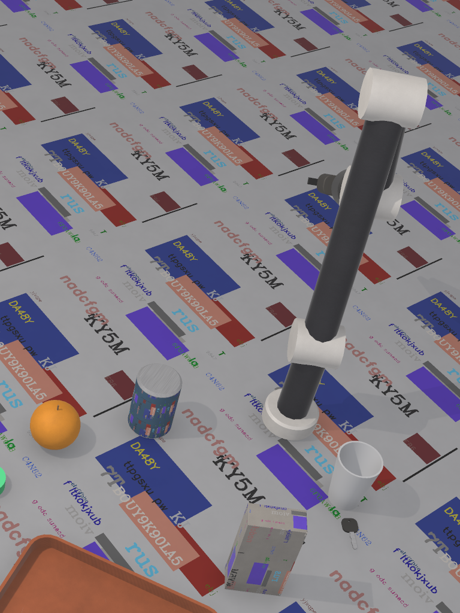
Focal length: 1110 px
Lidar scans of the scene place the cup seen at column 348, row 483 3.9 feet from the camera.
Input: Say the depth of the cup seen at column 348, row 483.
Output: 3.9 feet.
